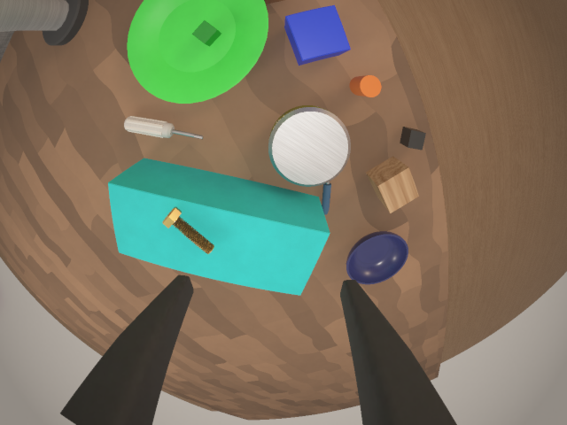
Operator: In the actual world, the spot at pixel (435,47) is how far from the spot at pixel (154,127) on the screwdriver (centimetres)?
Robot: 128.7 cm
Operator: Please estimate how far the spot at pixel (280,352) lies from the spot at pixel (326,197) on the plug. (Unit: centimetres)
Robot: 42.8 cm
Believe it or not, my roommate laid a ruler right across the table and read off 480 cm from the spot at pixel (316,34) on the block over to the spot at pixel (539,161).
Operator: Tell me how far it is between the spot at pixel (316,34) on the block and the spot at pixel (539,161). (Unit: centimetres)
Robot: 480 cm
